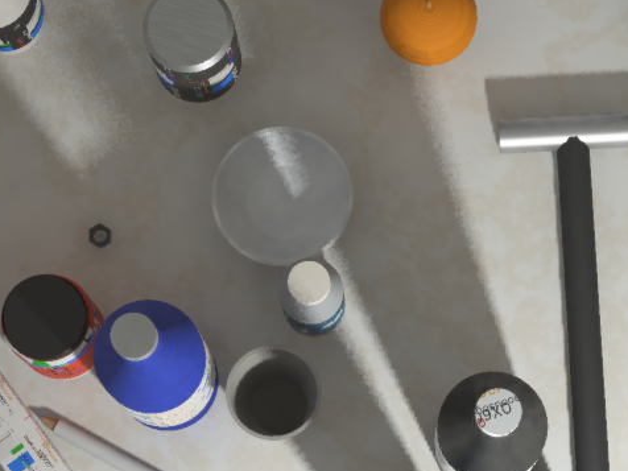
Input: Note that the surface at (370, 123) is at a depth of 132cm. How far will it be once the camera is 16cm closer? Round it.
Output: 116cm
